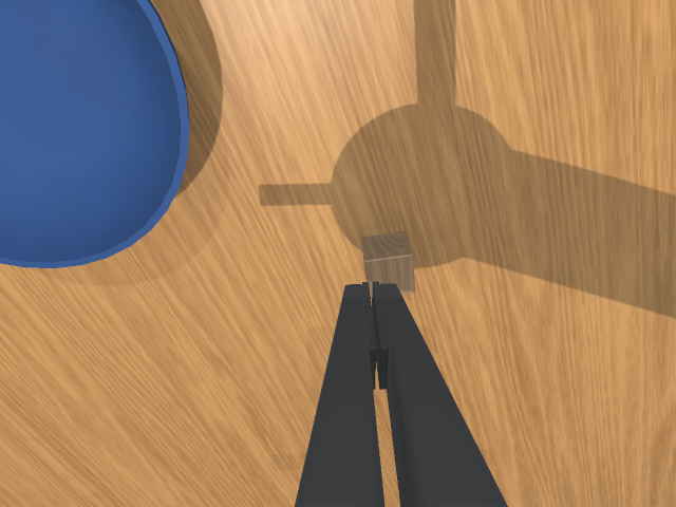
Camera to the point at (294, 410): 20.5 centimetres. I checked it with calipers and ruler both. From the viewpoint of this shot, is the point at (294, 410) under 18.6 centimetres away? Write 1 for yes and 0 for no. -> 0
